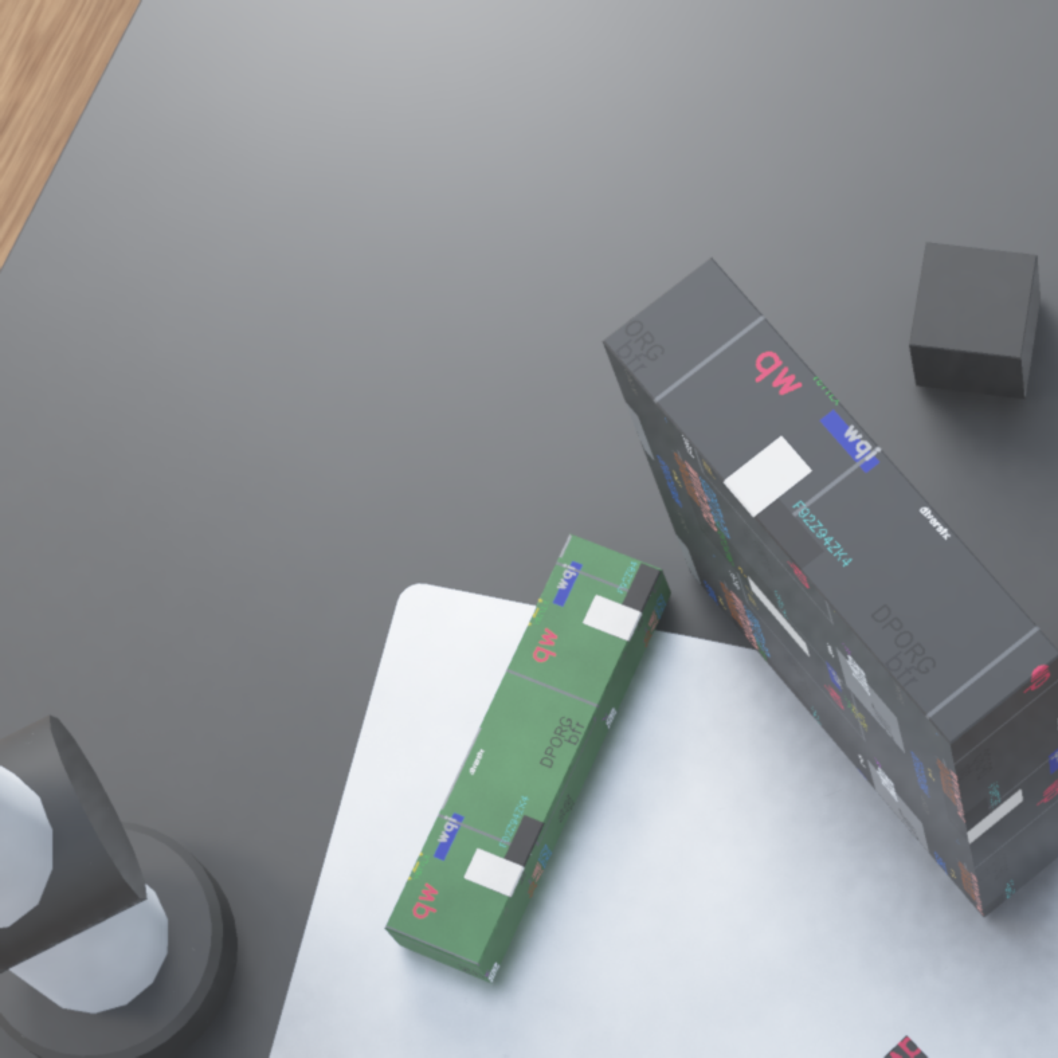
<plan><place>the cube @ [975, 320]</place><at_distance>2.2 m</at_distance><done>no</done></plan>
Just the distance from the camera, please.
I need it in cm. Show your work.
True size ≈ 5.5 cm
Endpoints: (914, 312), (1035, 327)
Size in pixels = sqrt((1035 - 914)^2 + (327 - 312)^2) = 122 px
Focal length ≈ 3660 px
Distance = focal length * true size / size in pixels = 3660 * 5.5 / 122 = 165.0 cm
